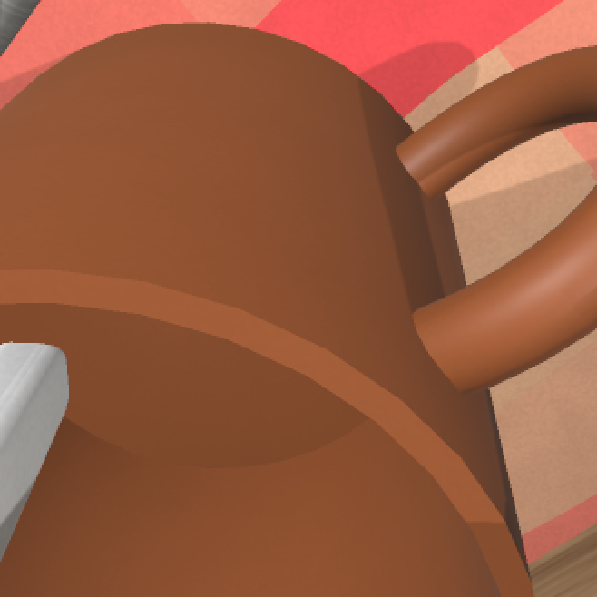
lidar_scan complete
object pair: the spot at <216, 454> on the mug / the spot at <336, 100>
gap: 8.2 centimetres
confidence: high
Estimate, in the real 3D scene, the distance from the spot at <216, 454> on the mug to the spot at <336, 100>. 8.2 centimetres
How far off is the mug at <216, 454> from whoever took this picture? 19.5 centimetres
